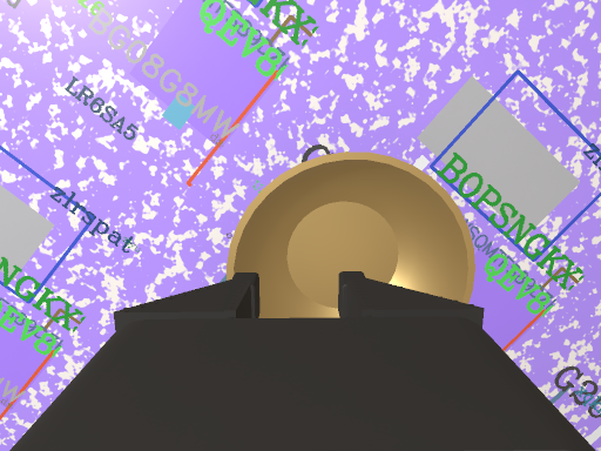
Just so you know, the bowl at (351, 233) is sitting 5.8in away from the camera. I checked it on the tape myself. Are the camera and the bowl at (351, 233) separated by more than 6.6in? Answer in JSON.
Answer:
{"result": false}
